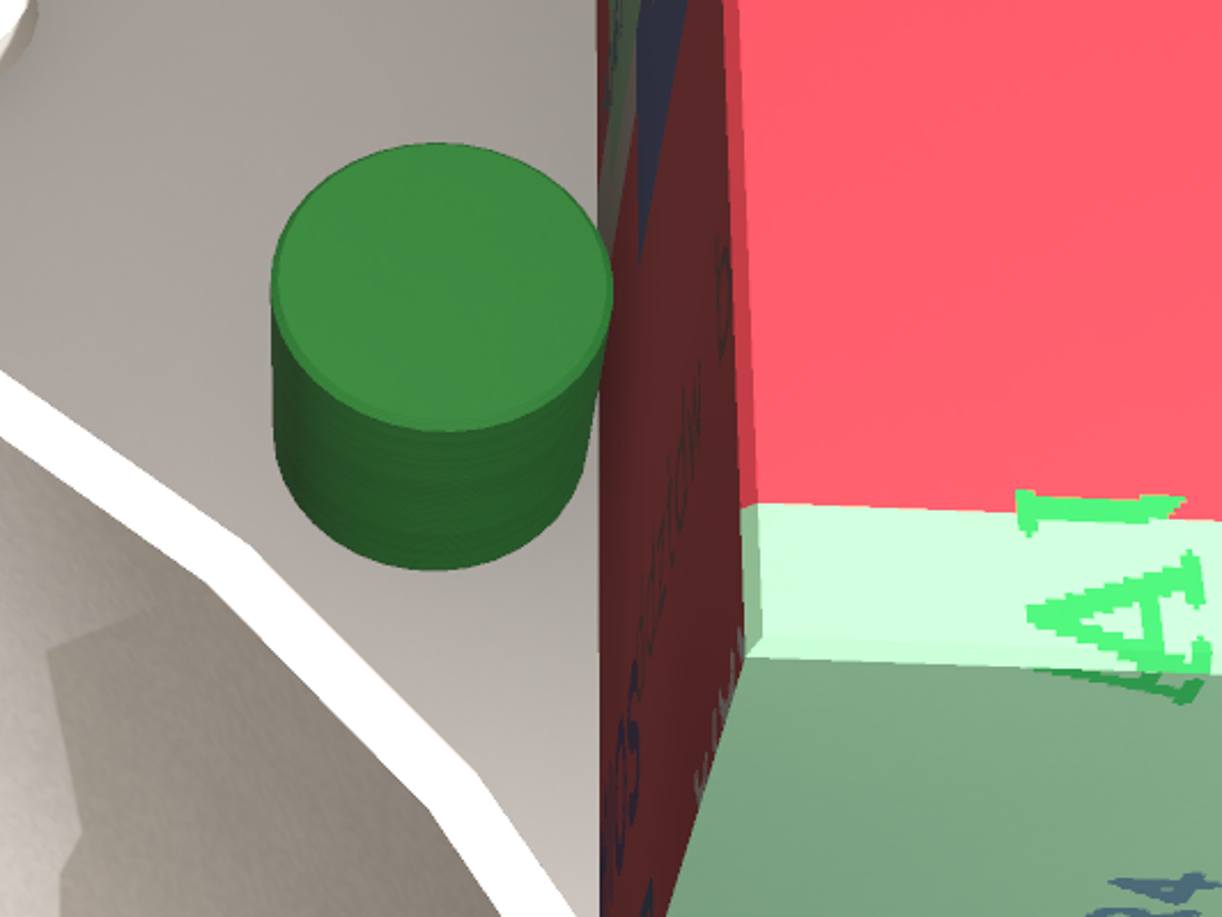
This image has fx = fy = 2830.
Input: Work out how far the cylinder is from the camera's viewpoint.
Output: 0.219 metres
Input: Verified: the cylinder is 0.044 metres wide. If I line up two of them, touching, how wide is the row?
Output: 0.088 metres
